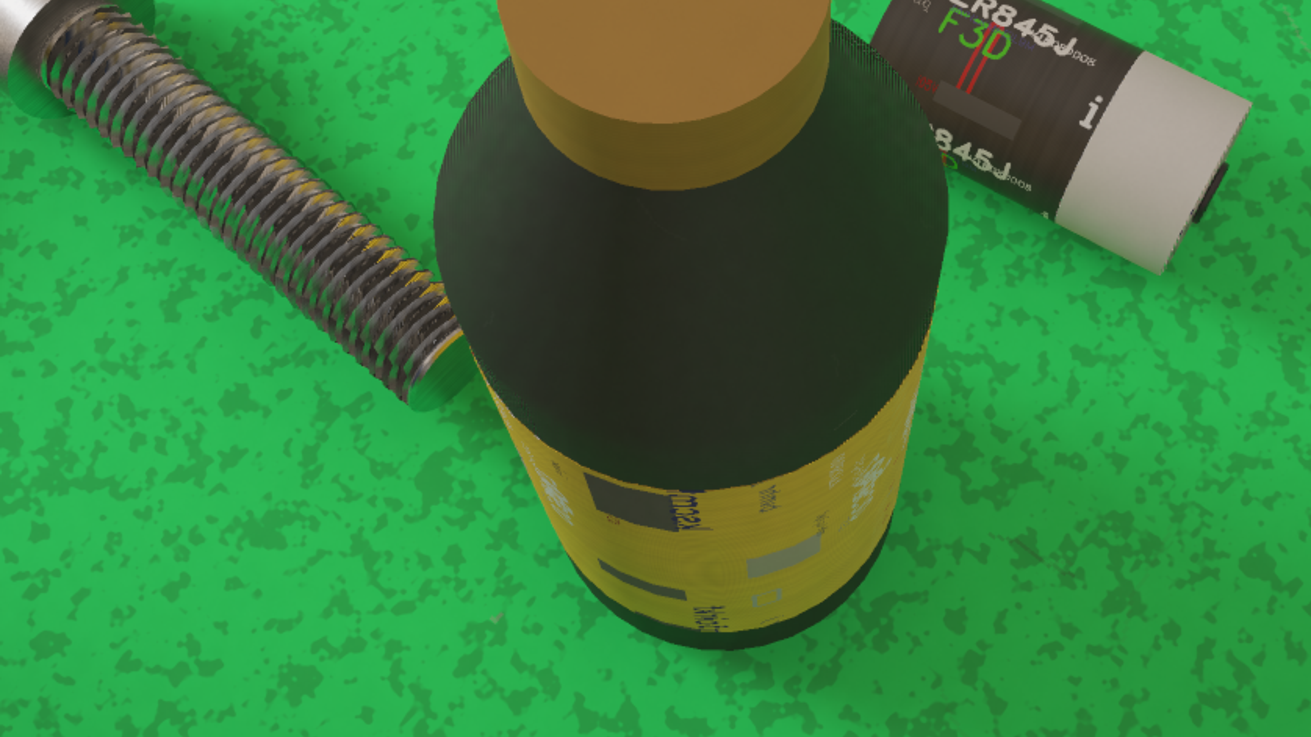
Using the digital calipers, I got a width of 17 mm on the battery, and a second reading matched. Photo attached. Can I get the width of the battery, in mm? From what you told me, 17 mm.
